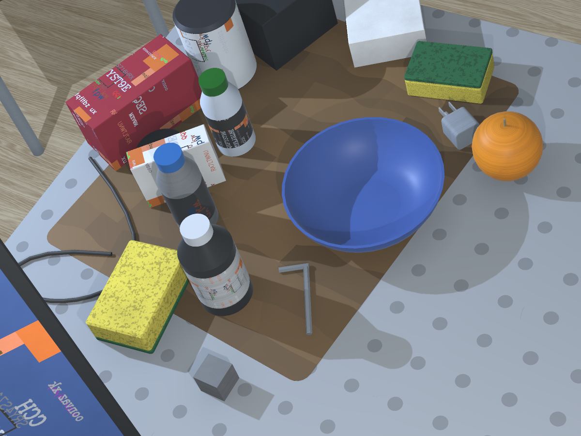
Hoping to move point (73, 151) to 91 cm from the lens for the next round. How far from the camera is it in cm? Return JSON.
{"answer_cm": 273.6}
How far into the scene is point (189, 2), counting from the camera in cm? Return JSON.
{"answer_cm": 135.2}
